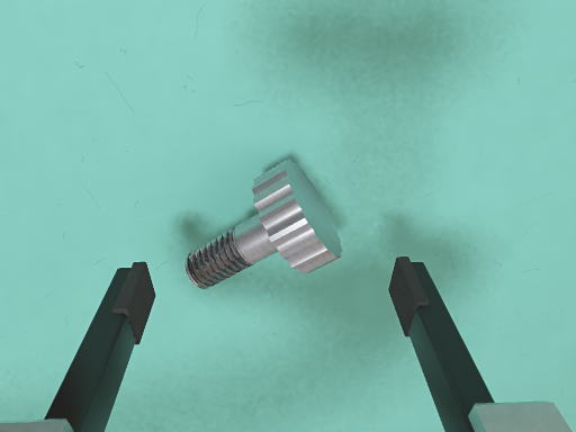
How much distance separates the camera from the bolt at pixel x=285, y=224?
5.4 inches

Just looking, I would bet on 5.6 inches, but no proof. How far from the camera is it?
5.4 inches

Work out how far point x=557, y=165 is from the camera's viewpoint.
7 inches

